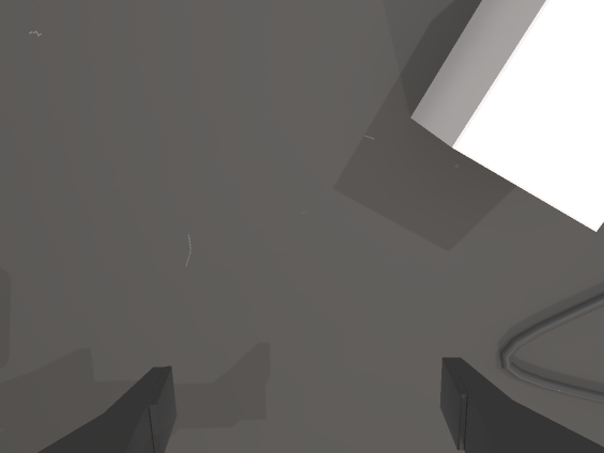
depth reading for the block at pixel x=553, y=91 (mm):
173
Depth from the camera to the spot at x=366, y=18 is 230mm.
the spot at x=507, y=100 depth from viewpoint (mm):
174
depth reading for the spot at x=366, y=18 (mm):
230
